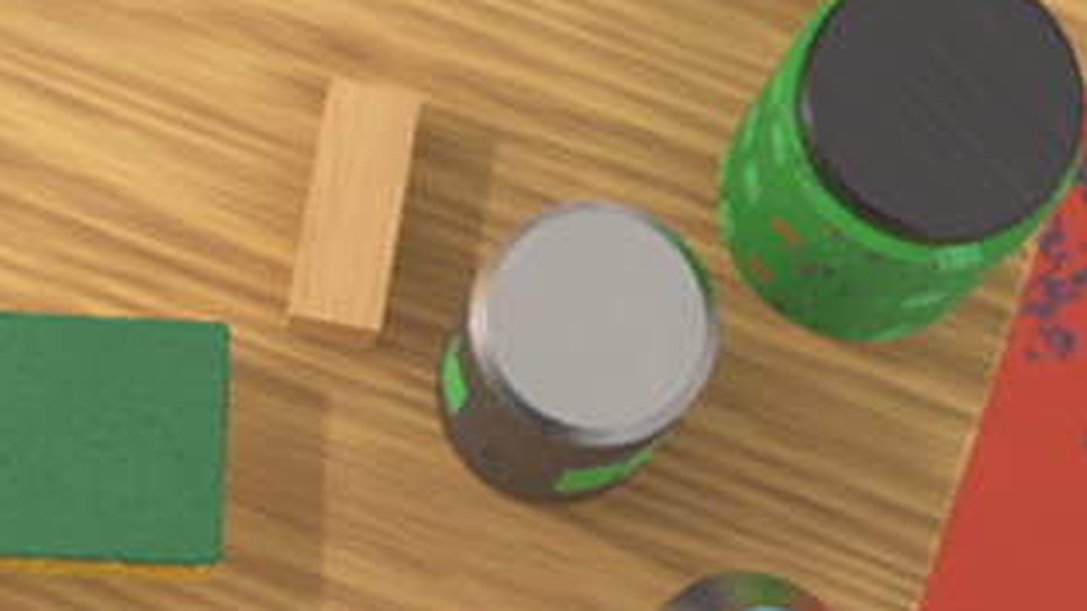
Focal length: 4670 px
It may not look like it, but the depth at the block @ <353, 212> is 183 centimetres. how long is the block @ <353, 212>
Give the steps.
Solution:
Depth = 183.0 cm (your figure)
Opposite edges: (330, 336), (375, 88)
Span in the image = sqrt((375 - 330)^2 + (336 - 88)^2) = 252 px
True span = depth * span in the image / focal length = 183.0 * 252 / 4670 = 9.9 cm
